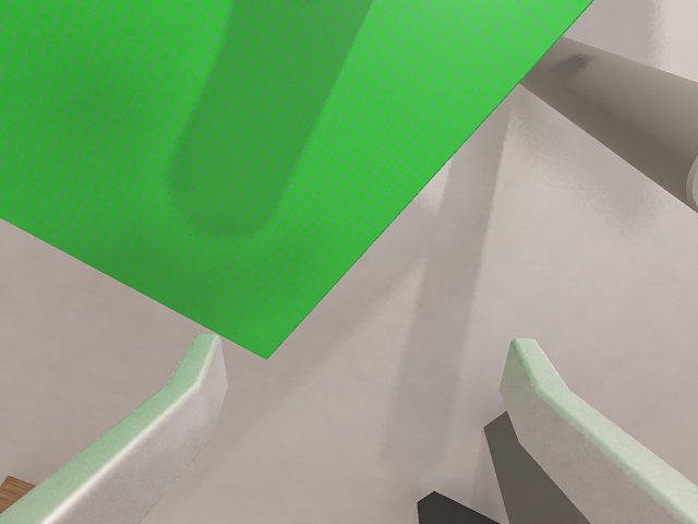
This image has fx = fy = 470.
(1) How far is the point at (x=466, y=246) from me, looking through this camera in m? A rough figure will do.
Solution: 1.26m.
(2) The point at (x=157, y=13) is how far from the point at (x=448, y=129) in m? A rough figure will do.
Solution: 0.23m.
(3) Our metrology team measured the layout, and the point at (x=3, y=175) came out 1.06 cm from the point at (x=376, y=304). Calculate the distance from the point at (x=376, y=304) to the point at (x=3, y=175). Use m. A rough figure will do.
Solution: I think there's been a mix-up: it looks like 1.06m, not 1.06 cm.
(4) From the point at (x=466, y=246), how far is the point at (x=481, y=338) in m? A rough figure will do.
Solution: 0.34m.
